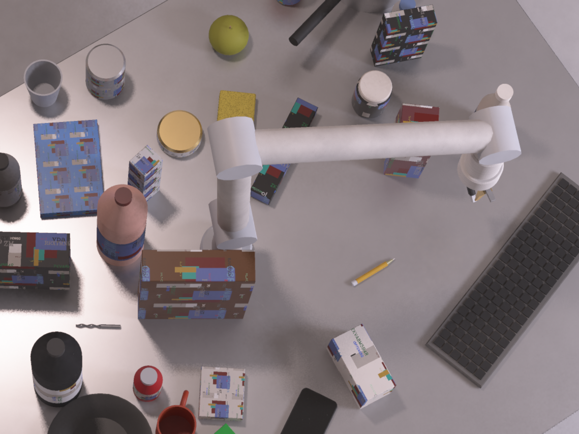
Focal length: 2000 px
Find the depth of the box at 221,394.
3.63 m

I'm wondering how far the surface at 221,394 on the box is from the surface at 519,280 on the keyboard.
0.6 m

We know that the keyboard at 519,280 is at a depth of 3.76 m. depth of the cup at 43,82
3.78 m

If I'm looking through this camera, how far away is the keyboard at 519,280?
3.76 m

